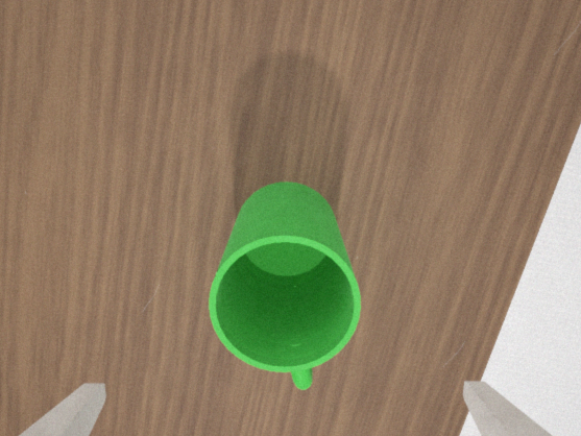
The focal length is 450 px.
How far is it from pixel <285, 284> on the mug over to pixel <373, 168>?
98 mm.
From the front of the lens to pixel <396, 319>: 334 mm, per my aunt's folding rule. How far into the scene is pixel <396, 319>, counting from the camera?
334 mm.
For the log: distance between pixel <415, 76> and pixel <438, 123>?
34 mm.
